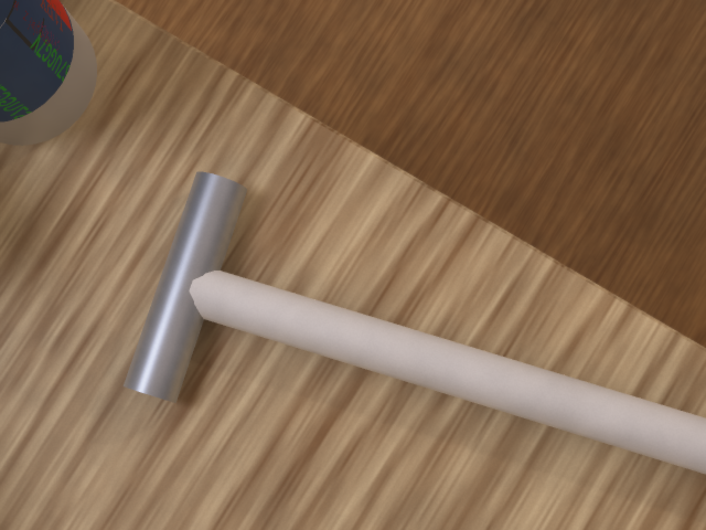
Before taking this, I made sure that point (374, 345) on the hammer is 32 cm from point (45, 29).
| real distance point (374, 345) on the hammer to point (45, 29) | 32 cm. |
